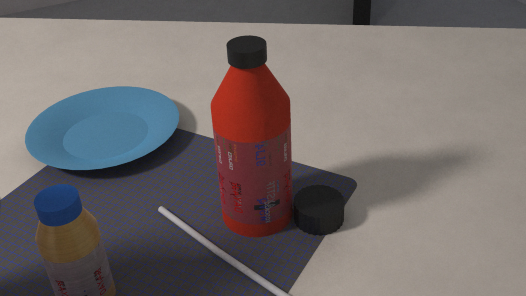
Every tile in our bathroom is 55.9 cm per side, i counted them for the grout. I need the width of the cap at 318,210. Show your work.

Depth ≈ 51.4 cm
Edges: (293, 210), (343, 210)
Size in the image = 343 - 293 = 50 px
Focal length ≈ 600 px
Actual size = depth × size in the image / focal length = 51.4 × 50 / 600 = 4.3 cm
